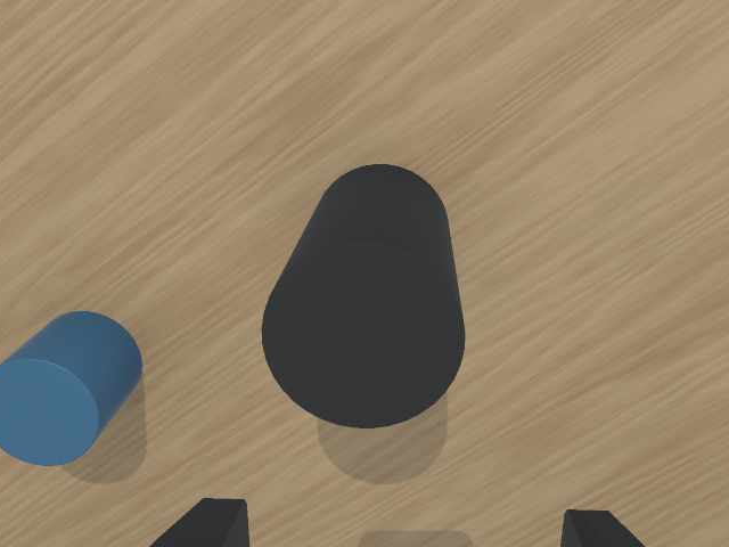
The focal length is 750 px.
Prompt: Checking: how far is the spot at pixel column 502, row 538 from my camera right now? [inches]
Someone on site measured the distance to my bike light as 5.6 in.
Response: 10.1 in

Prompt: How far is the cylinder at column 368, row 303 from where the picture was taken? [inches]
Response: 5.8 in

